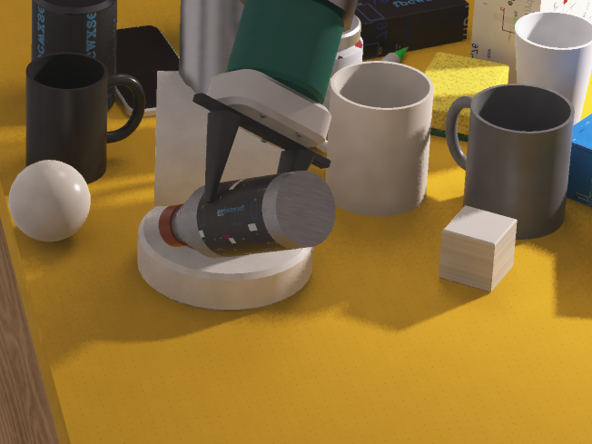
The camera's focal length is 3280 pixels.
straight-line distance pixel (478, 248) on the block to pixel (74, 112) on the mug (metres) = 0.4
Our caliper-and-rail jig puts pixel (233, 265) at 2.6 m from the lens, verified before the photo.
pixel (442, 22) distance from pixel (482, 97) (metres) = 0.3
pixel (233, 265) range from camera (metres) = 2.6
